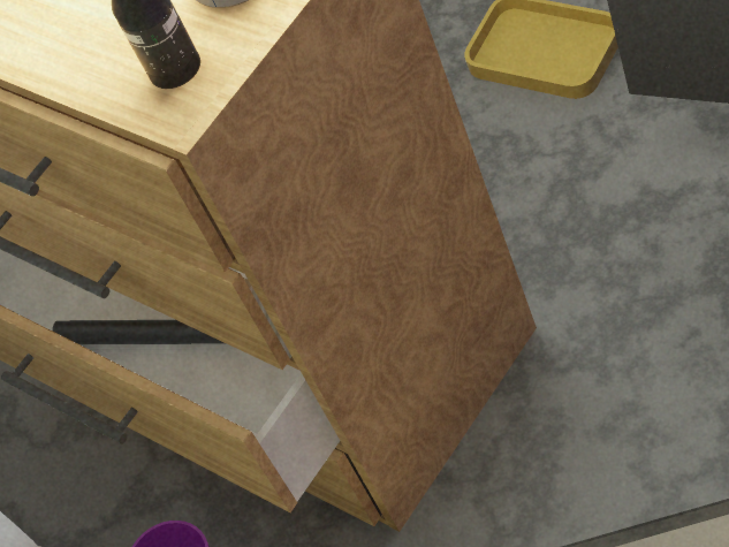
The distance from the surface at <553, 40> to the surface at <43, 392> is 2.6 feet.
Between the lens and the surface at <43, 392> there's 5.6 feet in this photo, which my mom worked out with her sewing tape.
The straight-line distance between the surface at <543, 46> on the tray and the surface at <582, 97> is 0.3 feet.
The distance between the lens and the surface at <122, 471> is 6.3 feet.
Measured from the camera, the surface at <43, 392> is 5.6 feet away.
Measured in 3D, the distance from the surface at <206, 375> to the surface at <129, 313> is 0.4 feet.
